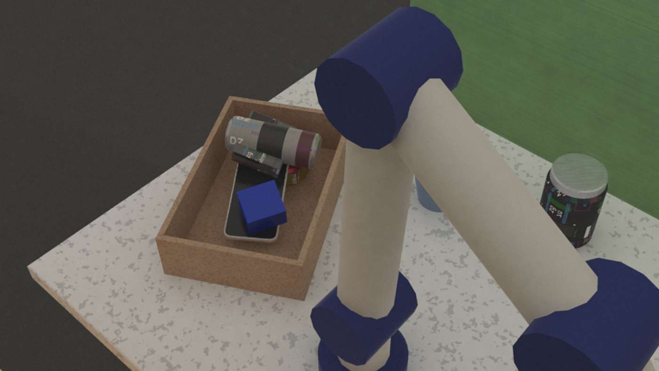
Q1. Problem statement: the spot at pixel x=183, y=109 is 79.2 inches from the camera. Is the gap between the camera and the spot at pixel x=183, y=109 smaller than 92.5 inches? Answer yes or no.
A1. yes

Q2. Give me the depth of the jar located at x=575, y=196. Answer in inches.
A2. 30.1 inches

